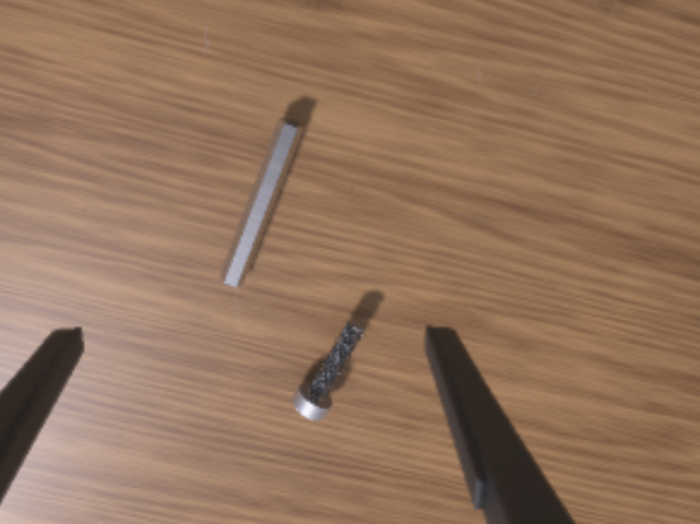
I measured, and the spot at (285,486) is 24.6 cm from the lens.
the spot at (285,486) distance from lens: 24.6 cm
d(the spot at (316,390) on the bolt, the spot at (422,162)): 7.9 cm
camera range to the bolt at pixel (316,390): 22 cm
